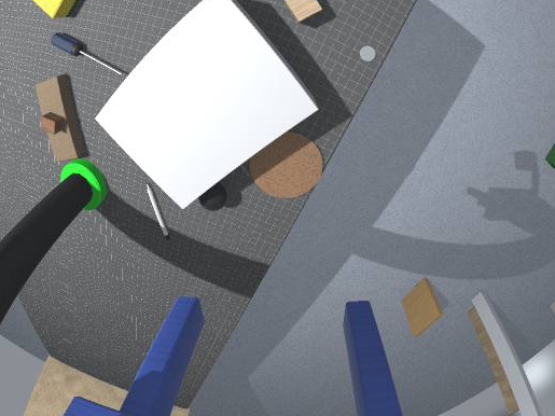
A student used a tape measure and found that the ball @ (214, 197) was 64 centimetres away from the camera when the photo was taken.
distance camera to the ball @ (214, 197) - 64 centimetres
